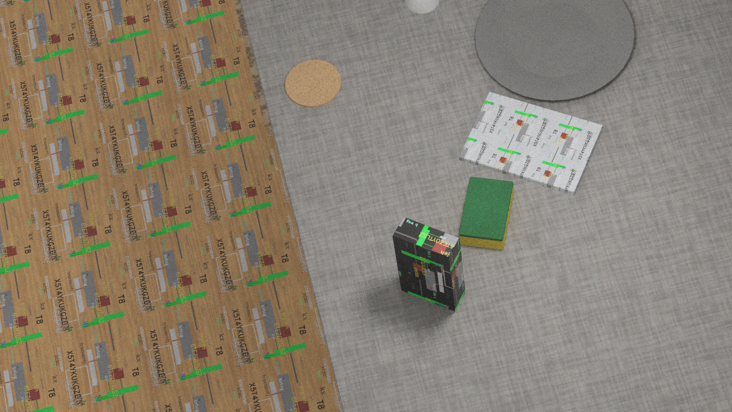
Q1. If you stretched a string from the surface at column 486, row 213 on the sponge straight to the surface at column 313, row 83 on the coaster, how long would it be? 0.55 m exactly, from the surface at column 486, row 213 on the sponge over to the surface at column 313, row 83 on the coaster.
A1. 0.55 m.

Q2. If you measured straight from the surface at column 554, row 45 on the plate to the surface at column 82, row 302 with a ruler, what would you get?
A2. Around 1.67 m.

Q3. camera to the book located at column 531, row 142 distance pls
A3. Around 4.51 m.

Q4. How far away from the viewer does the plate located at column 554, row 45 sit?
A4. Around 4.65 m.

